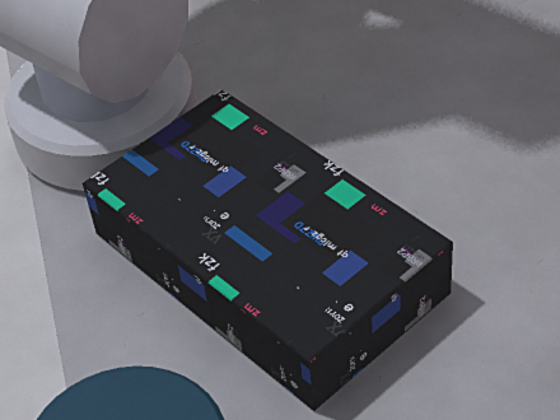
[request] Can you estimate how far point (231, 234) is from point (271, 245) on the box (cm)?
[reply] 2
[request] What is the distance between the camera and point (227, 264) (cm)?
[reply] 59
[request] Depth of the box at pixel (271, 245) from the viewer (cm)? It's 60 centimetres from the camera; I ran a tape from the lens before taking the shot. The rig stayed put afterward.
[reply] 60
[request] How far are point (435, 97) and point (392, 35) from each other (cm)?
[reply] 6
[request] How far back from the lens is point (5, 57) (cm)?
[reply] 78
